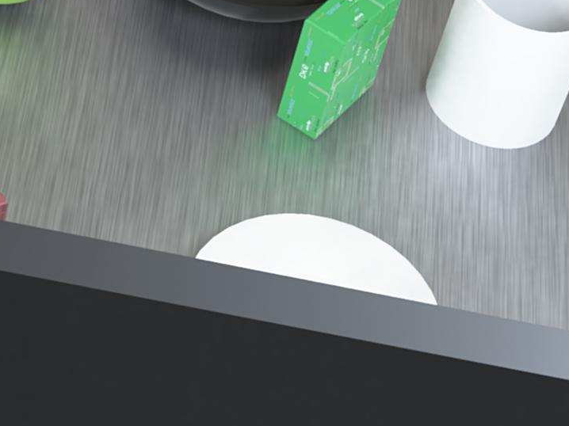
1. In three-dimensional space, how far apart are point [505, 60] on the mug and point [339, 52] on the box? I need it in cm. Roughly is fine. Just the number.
11
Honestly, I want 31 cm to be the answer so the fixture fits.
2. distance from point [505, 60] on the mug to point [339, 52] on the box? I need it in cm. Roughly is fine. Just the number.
11
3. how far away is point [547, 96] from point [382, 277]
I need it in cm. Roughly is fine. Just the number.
18
